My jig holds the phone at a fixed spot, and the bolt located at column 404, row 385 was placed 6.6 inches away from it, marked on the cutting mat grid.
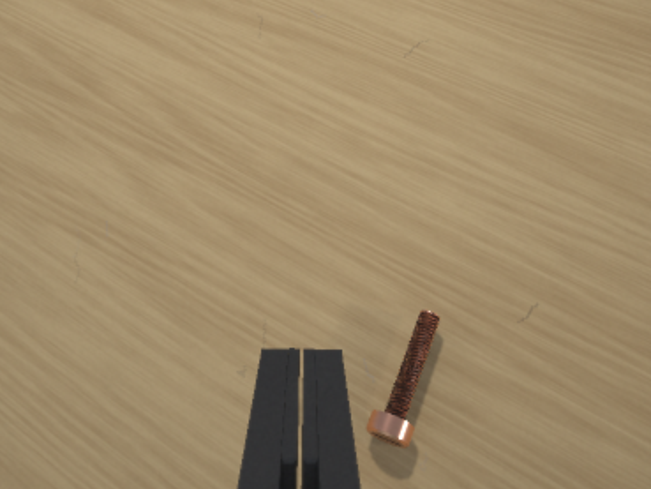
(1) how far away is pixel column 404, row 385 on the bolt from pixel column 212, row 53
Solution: 5.4 inches
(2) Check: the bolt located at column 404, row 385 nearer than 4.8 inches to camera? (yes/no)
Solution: no
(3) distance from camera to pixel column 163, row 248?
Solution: 7.8 inches
